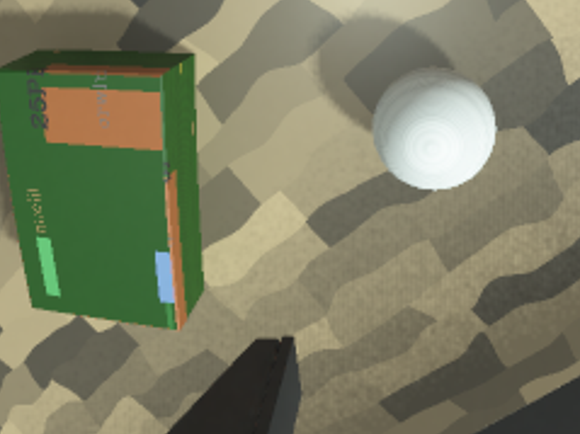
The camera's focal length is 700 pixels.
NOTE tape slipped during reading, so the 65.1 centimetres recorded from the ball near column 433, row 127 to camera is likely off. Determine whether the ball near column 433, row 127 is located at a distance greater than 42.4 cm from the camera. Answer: no
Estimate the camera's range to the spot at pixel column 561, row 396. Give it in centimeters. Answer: 76
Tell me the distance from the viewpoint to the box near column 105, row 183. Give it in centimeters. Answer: 24.3
